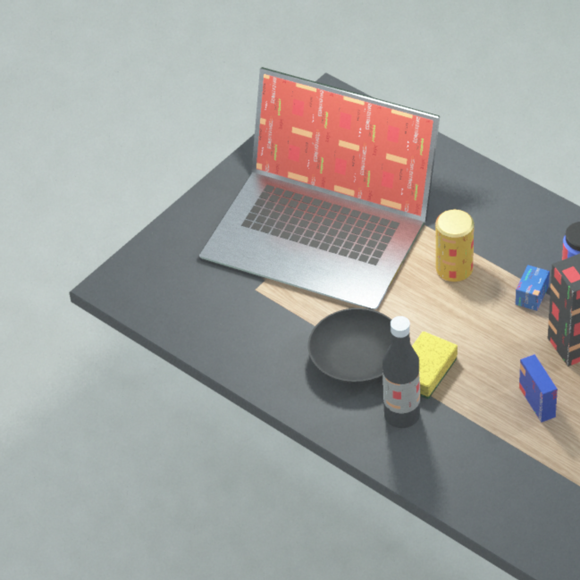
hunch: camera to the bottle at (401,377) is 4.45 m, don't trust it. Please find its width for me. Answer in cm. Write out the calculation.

Depth ≈ 340.1 cm
Opposite edges: (382, 372), (419, 372)
Size in the image = 419 - 382 = 37 px
Focal length ≈ 2110 px
True size = depth · size in the image / focal length = 340.1 · 37 / 2110 = 6.0 cm
